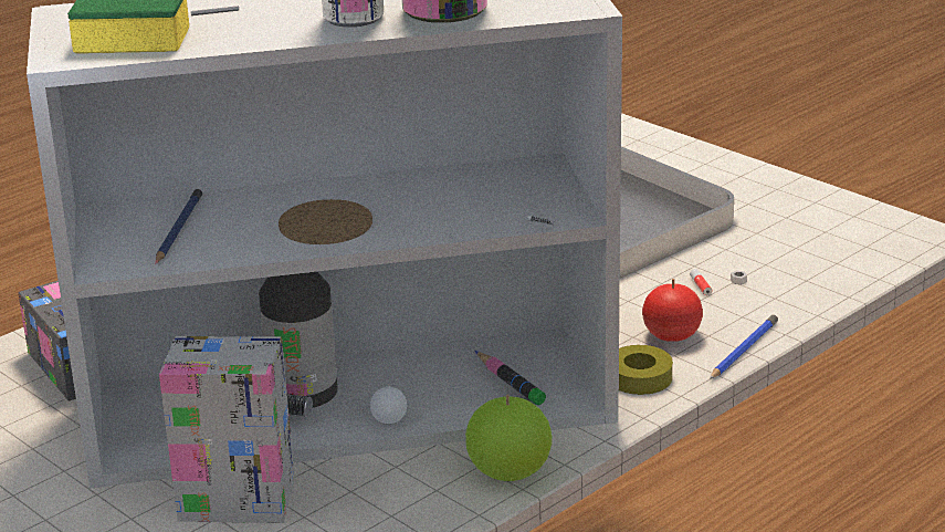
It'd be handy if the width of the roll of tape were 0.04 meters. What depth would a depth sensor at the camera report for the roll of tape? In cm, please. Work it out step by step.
Actual span: about 5.2 cm
Endpoints: (619, 369), (672, 369)
Span in pixels = 672 - 619 = 53 px
Focal length: about 1810 px
Depth = focal length * actual span / span in pixels = 1810 * 5.2 / 53 = 177.6 cm
